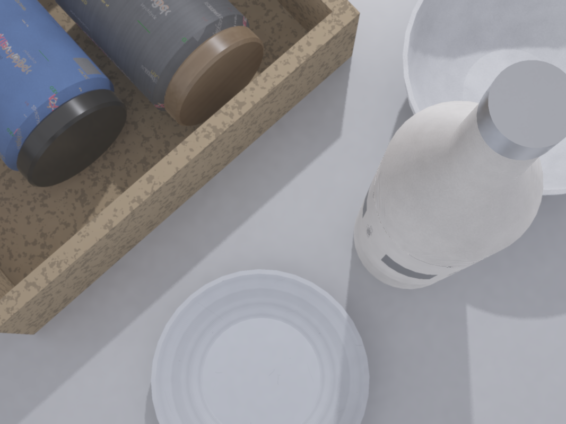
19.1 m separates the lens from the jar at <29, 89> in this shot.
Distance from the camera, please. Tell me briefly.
Roughly 19.1 inches. The 19.1 m figure must have the wrong number or unit.
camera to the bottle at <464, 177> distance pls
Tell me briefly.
About 12.5 inches.
